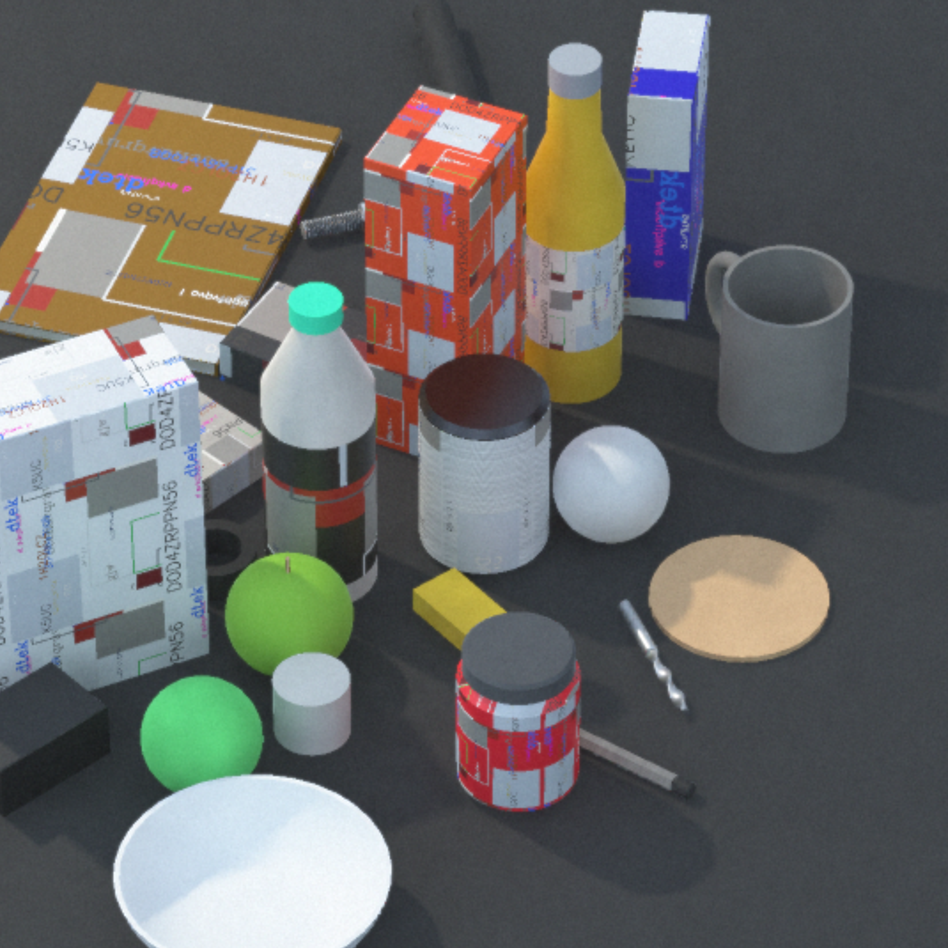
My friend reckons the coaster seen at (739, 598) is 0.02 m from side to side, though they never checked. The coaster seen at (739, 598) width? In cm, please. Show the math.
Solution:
Distance ~ 325.9 cm
Edge pixels: (649, 598), (828, 598)
Apparent size = 828 - 649 = 179 px
Focal length ~ 5760 px
Physical size = distance * apparent size / focal length = 325.9 * 179 / 5760 = 10.1 cm
